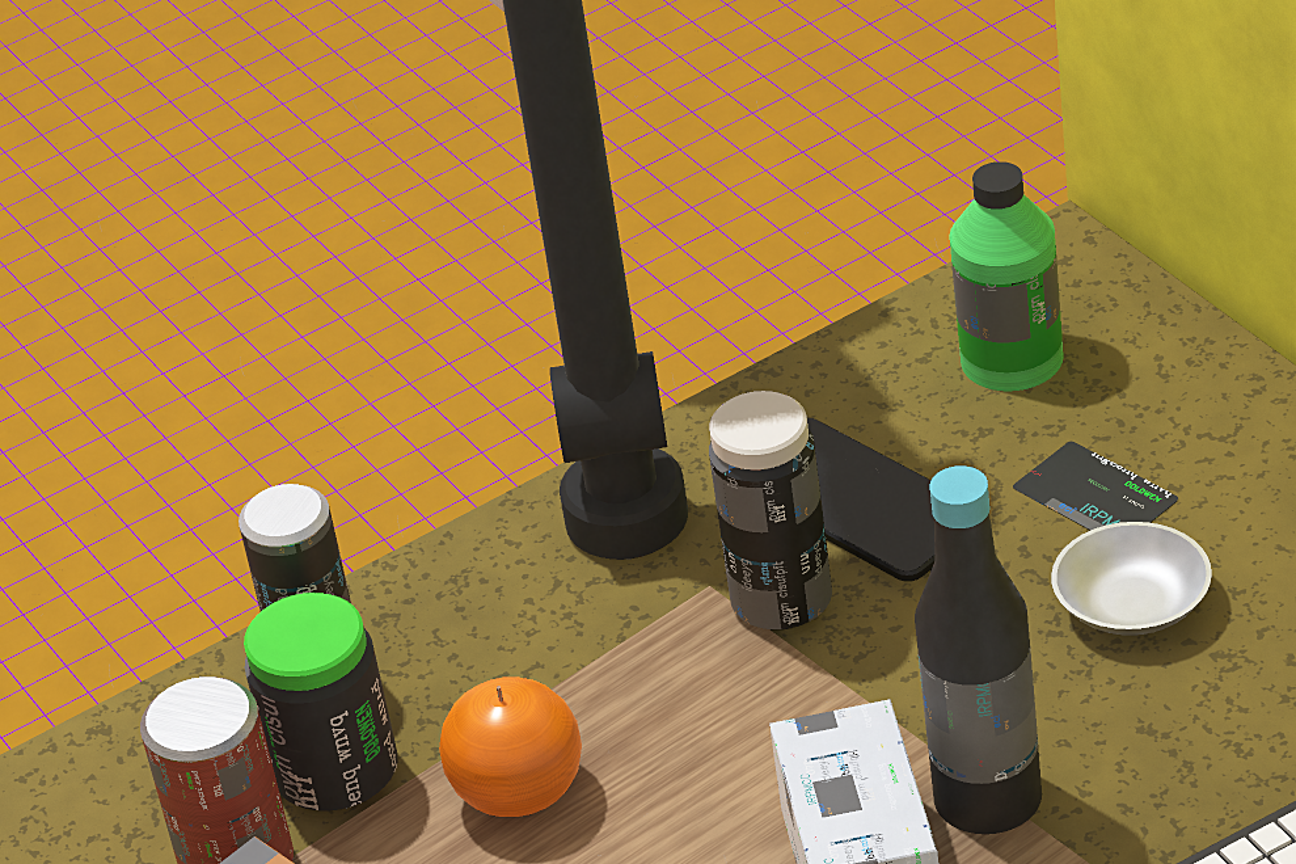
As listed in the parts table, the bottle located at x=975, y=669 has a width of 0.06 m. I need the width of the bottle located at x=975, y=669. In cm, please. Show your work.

True span ≈ 6.0 cm (from the question)
No estimate is needed, so the answer is 6.0 cm.
